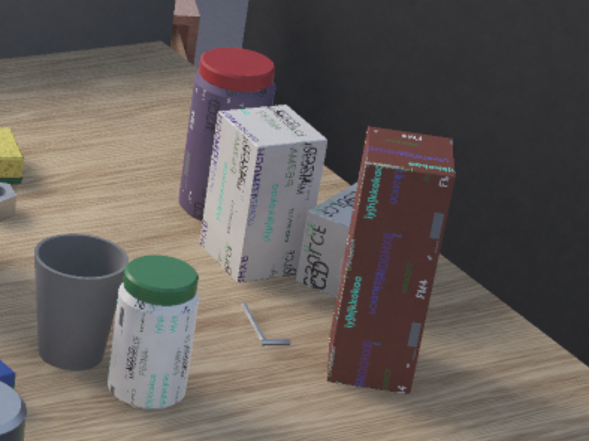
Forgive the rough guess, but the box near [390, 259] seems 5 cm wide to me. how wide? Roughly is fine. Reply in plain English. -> About 7 cm across.
